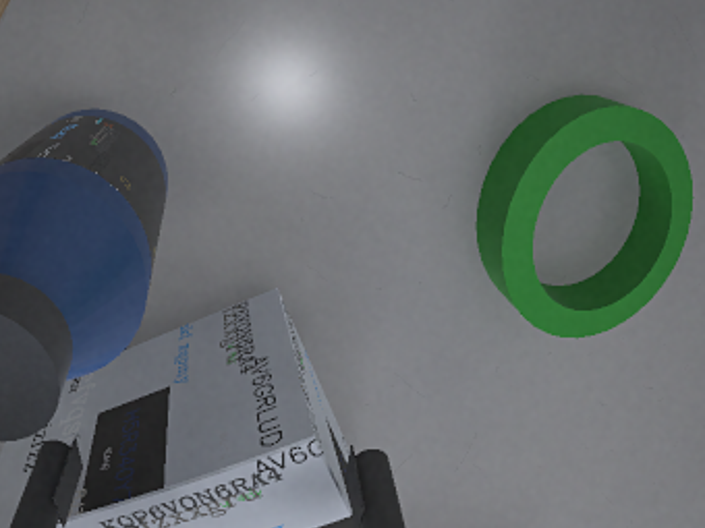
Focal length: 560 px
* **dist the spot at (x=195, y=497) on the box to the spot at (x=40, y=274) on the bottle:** 8.5 cm
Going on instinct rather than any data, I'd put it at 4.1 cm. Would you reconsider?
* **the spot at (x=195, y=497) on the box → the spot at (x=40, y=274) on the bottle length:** 8.5 cm
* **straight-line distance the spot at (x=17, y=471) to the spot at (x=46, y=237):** 12.2 cm
